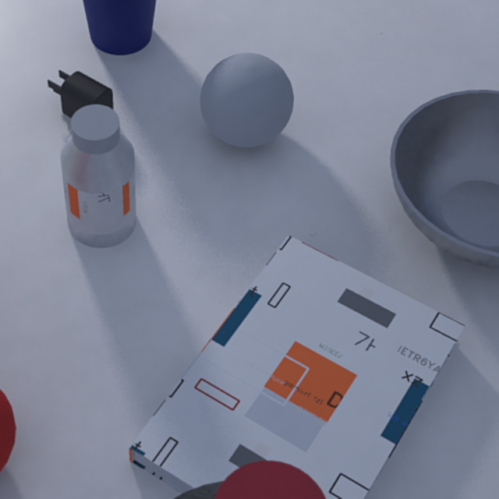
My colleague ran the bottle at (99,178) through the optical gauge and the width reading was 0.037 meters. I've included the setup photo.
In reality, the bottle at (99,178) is 0.037 meters wide.
